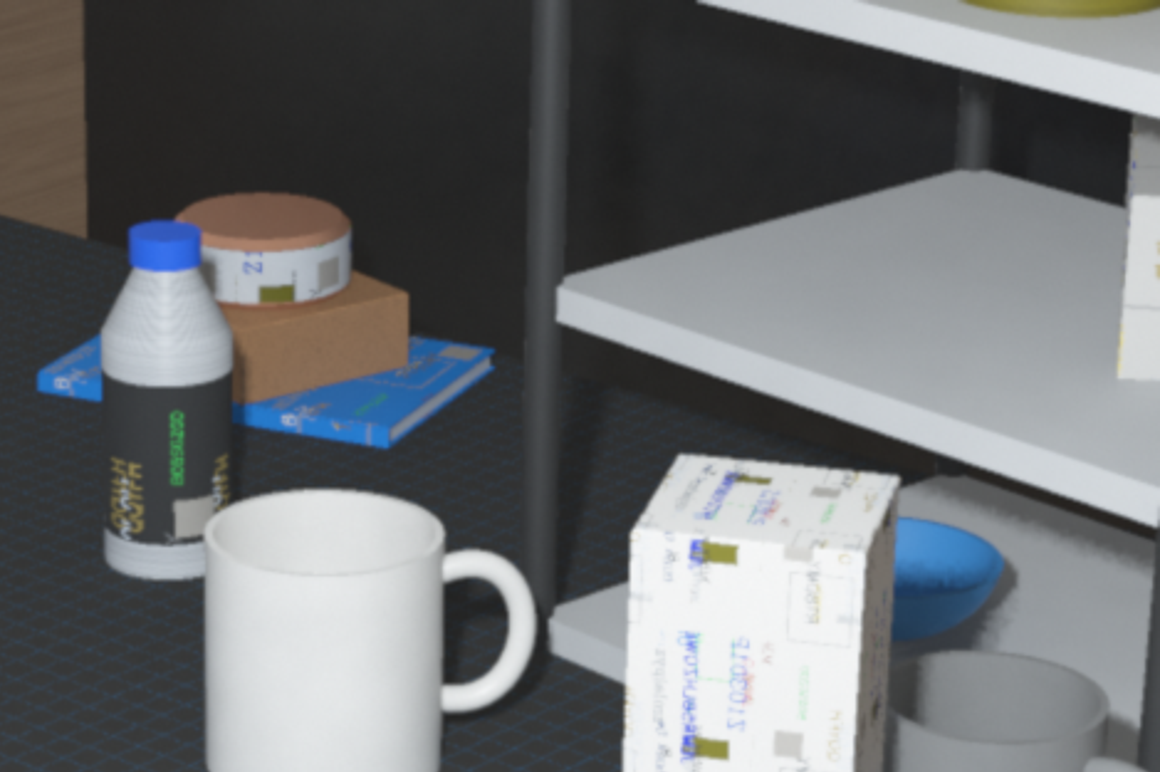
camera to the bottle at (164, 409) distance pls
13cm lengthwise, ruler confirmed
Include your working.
Physical size = 13.0 cm (as stated)
Edge pixels: (166, 221), (166, 577)
Size in pixels = 577 − 221 = 356 px
Focal length ≈ 3920 px
Depth = focal length × physical size / size in pixels = 3920 × 13.0 / 356 = 143.1 cm
